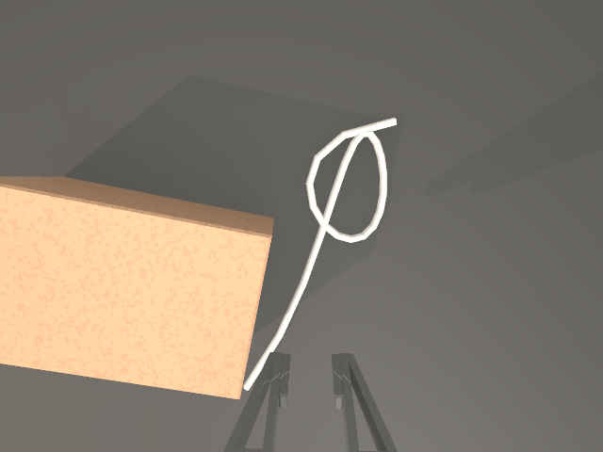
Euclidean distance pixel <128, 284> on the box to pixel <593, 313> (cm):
19
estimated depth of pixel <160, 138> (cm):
14
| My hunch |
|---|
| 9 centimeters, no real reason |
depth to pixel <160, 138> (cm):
14
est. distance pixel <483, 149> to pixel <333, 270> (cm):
8
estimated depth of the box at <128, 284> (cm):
10
